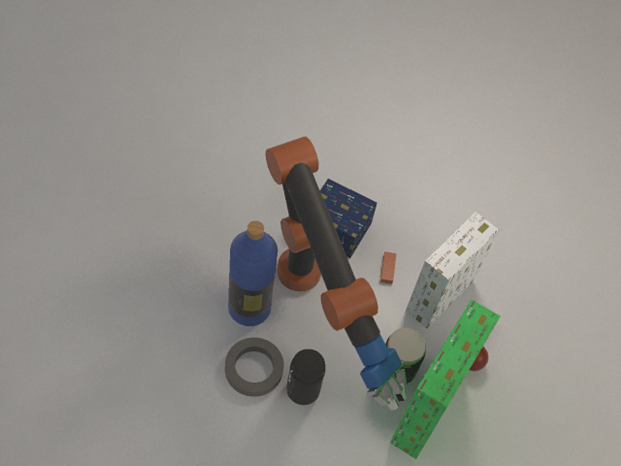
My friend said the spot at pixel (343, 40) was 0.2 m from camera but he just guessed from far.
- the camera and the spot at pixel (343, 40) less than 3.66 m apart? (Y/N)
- Y
